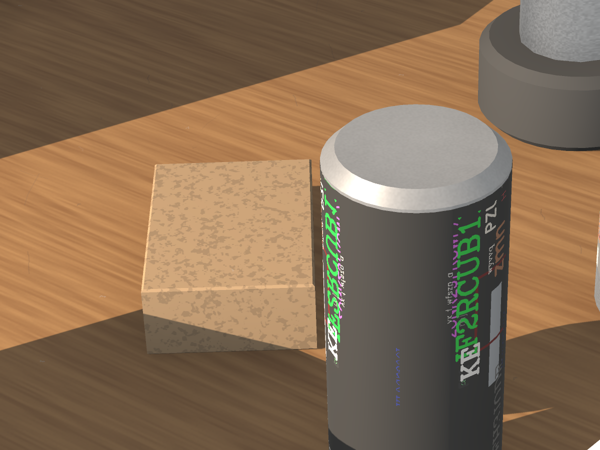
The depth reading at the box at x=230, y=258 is 25.1 inches.
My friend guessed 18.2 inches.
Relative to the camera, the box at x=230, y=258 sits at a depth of 25.1 inches.
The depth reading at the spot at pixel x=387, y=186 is 18.8 inches.
